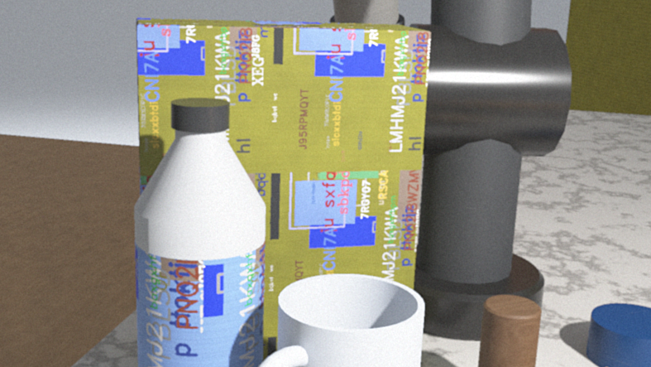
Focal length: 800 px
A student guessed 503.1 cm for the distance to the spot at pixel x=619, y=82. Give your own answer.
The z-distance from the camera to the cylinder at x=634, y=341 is 51.8 cm.
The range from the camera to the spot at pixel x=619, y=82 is 451 cm.
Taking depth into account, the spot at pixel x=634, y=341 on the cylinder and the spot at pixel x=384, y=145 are 20.7 cm apart.
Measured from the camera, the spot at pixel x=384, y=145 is 50.6 cm away.
